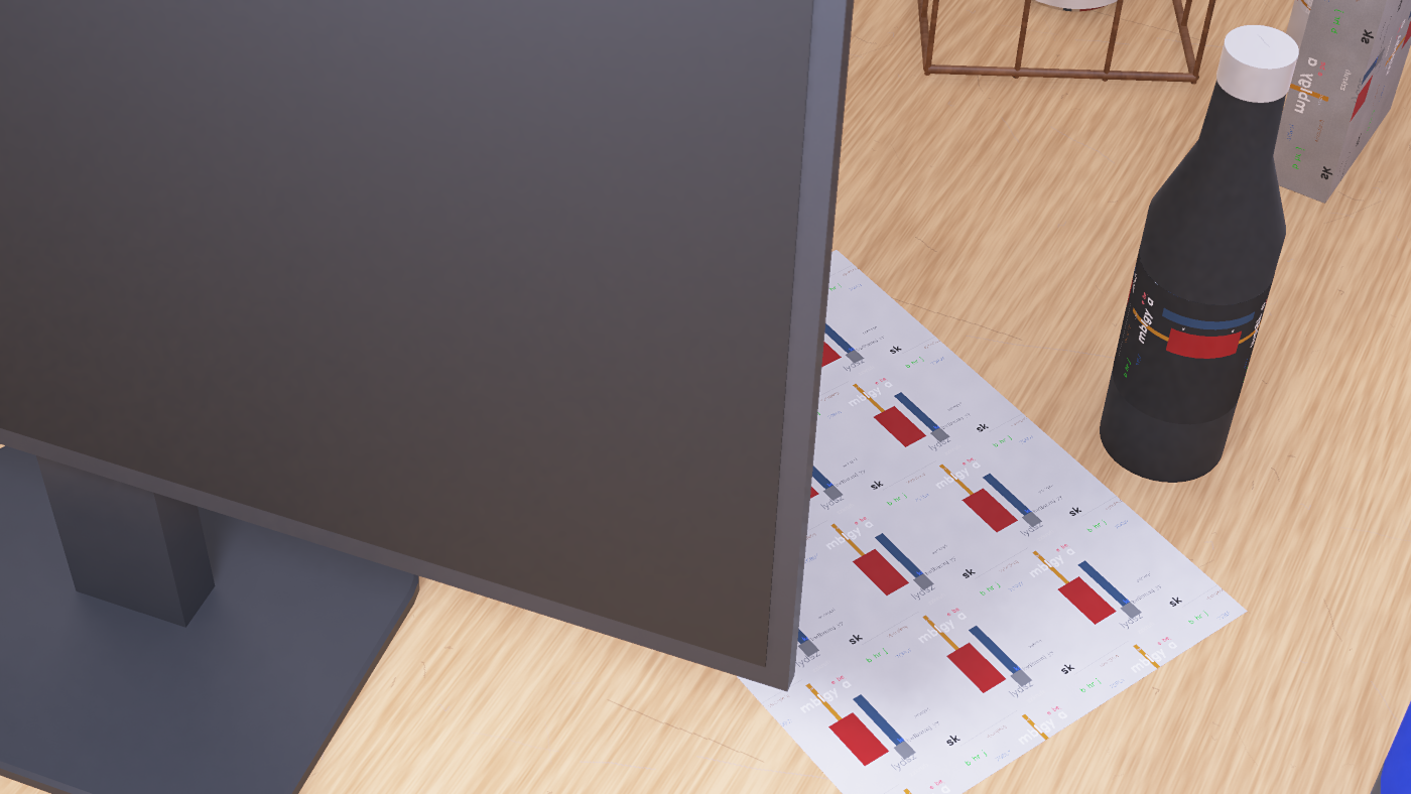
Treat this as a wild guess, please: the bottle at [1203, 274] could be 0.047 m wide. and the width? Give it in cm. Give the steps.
Distance: about 92.6 cm
Edge pixels: (1143, 234), (1274, 271)
Size in pixels = sqrt((1274 - 1143)^2 + (271 - 234)^2) = 136 px
Focal length: about 2120 px
True size = distance * size in pixels / focal length = 92.6 * 136 / 2120 = 5.9 cm
